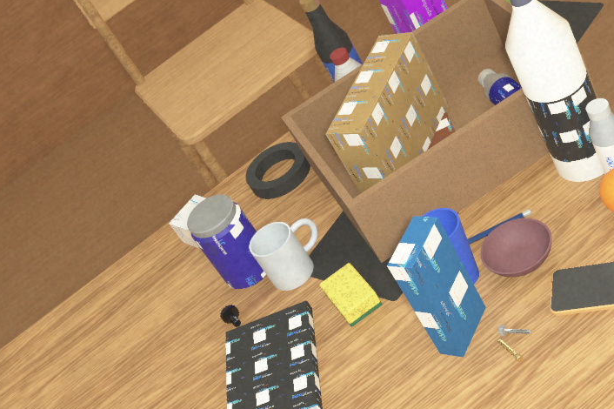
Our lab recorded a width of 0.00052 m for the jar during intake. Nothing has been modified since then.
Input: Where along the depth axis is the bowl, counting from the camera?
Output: 1.5 m
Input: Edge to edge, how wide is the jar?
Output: That 0.00052 m doesn't fit this picture. I'd estimate 0.08 m.
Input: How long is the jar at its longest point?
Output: 0.15 m
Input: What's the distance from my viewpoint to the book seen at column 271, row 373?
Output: 1.52 m
